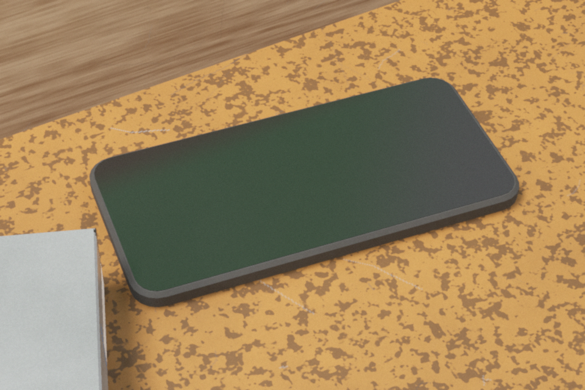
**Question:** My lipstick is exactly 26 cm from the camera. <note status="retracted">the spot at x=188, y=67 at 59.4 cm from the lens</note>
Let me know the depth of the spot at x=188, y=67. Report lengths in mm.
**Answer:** About 726 millimeters.

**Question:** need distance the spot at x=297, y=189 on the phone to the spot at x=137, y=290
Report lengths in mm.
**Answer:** About 75 millimeters.

